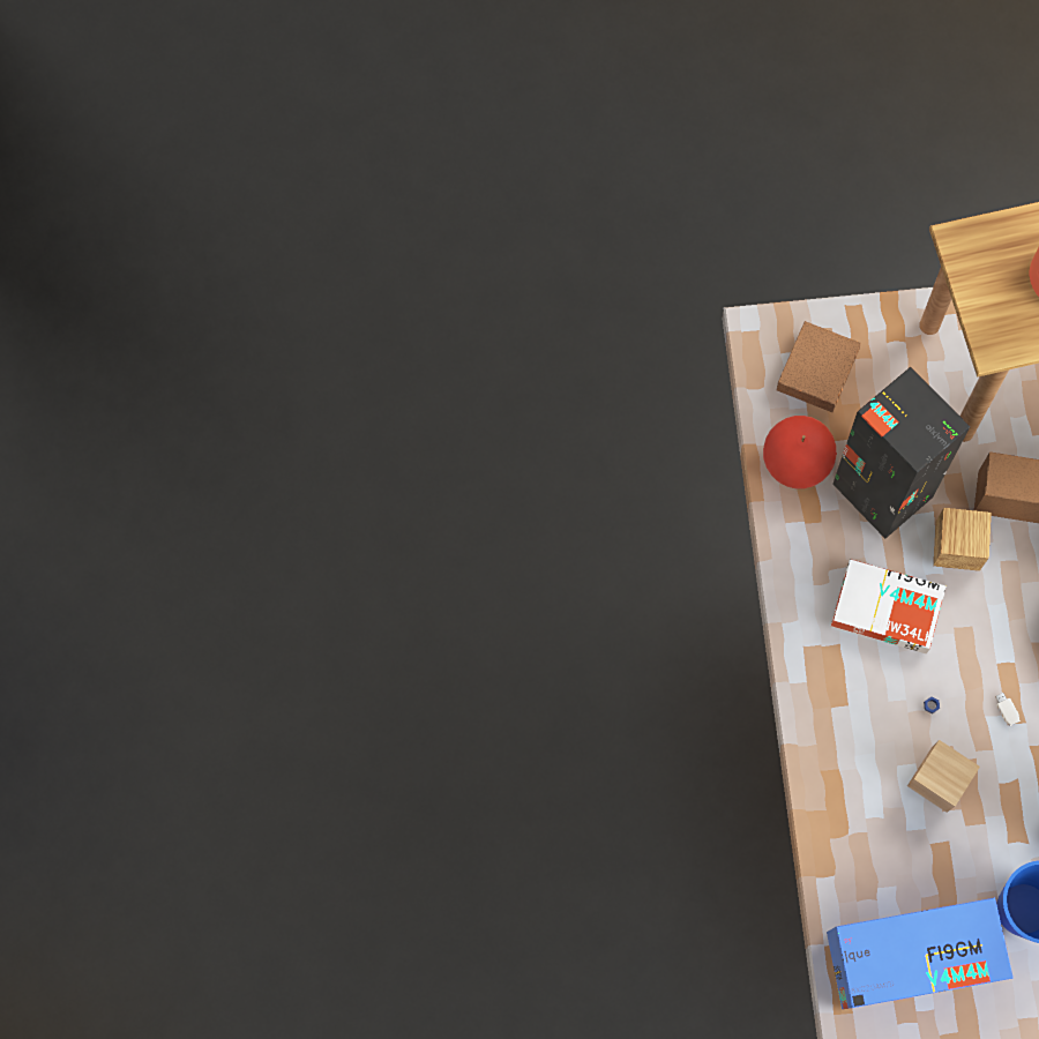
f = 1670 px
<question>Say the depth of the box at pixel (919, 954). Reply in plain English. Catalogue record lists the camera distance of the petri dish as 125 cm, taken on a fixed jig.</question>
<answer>Roughly 135 cm from the viewpoint.</answer>
